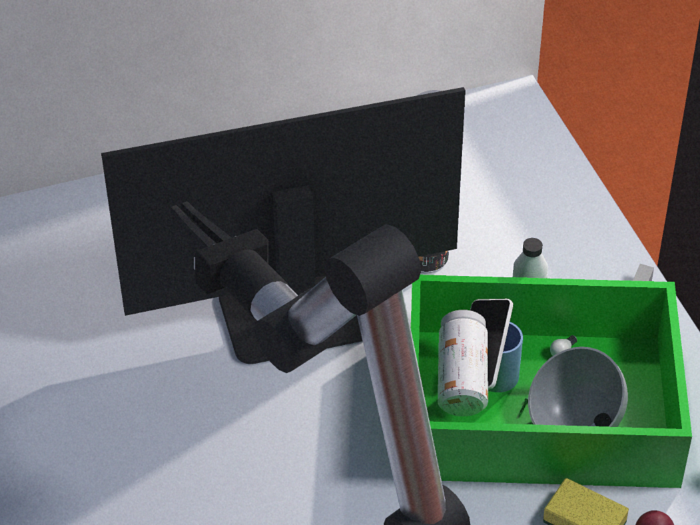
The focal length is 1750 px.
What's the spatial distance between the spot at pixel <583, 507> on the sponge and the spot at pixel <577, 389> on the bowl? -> Roughly 0.21 meters.
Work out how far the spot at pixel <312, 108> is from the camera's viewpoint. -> Roughly 3.07 meters.
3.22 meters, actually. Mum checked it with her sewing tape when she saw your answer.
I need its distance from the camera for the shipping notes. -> 3.22 meters.
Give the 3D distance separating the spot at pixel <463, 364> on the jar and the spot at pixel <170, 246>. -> Roughly 0.49 meters.
